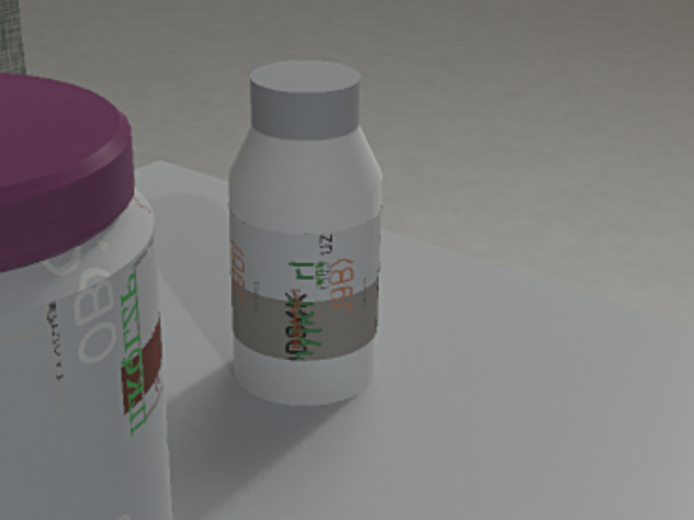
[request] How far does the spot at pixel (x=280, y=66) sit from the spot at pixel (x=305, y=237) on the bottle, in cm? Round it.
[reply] 5 cm
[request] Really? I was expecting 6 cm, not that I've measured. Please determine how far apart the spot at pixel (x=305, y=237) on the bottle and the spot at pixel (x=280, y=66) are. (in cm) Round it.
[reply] 5 cm
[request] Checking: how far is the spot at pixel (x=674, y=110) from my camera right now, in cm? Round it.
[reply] 309 cm
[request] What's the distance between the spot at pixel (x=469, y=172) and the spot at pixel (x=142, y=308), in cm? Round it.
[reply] 248 cm
